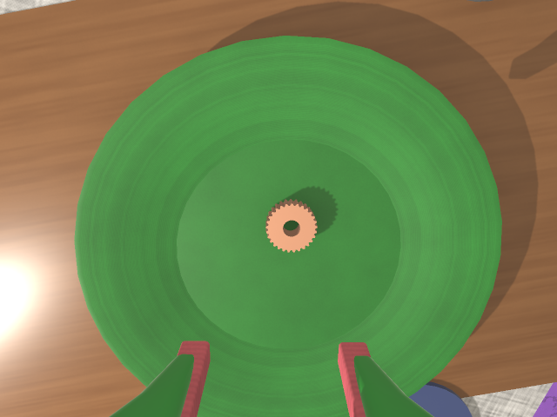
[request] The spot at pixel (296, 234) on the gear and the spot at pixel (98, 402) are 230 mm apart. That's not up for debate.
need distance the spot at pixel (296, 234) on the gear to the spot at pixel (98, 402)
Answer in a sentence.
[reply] The 3D distance between the spot at pixel (296, 234) on the gear and the spot at pixel (98, 402) comes to 230 mm.
